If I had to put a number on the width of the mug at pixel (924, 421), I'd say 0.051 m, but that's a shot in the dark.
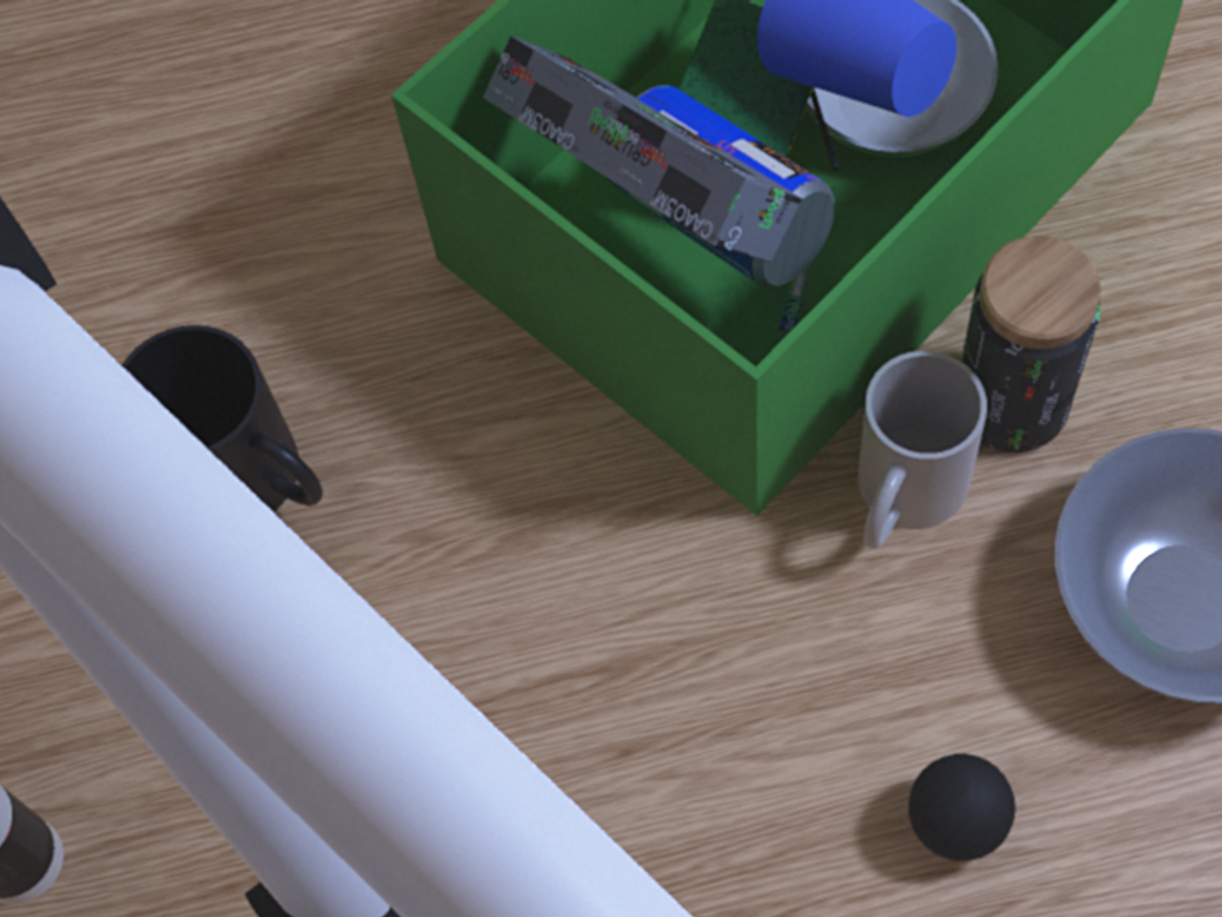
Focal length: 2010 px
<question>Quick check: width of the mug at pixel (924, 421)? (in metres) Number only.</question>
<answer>0.062</answer>
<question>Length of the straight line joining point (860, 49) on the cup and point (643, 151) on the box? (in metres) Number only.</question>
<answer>0.156</answer>
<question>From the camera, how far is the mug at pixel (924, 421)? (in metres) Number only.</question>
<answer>1.169</answer>
